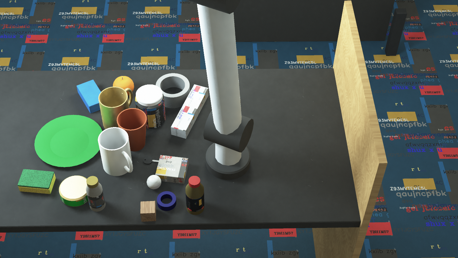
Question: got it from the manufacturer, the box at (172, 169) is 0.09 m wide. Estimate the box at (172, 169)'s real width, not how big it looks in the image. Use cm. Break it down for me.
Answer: Physical size = 9.0 cm, as given
There's nothing to calculate: the width is 9.0 cm.
